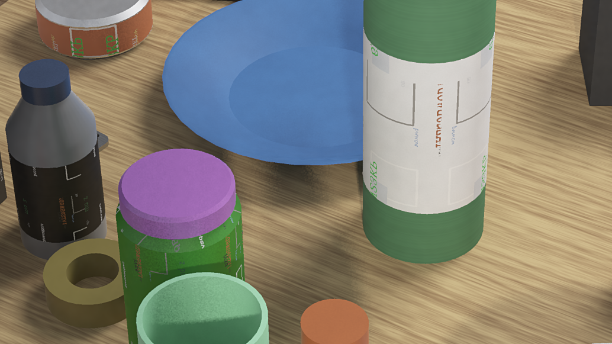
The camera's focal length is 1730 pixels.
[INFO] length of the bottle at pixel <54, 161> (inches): 4.7
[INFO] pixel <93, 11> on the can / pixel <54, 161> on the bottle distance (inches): 9.2
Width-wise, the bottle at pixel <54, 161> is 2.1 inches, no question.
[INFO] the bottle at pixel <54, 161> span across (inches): 2.1
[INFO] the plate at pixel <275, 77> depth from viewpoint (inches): 47.6
